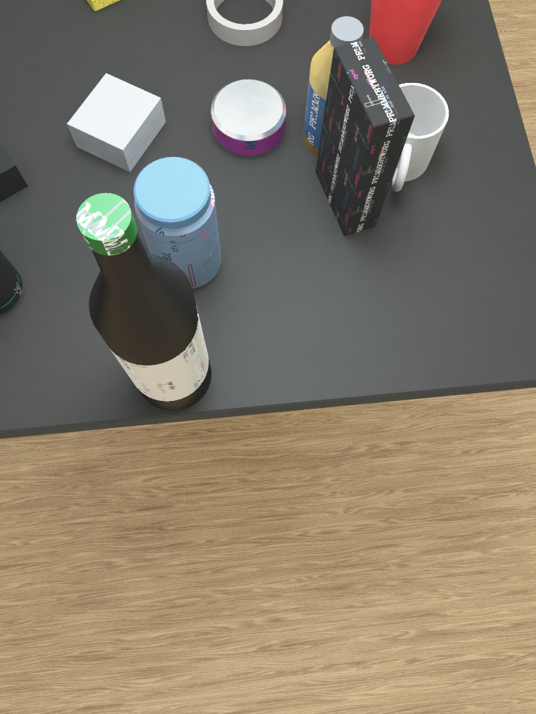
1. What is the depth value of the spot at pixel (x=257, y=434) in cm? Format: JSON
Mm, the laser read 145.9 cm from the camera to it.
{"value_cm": 145.9}
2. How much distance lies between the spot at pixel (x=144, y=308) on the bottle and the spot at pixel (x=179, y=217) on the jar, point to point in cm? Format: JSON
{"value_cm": 14.7}
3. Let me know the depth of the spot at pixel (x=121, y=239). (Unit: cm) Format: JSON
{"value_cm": 33.6}
